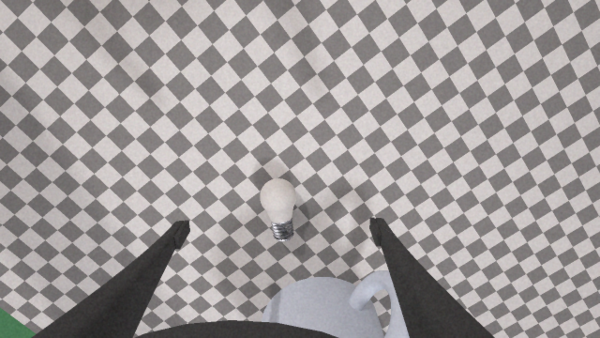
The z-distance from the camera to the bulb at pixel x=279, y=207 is 189 millimetres.
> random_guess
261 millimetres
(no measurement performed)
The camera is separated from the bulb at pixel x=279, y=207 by 189 millimetres.
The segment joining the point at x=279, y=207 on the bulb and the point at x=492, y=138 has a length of 122 millimetres.
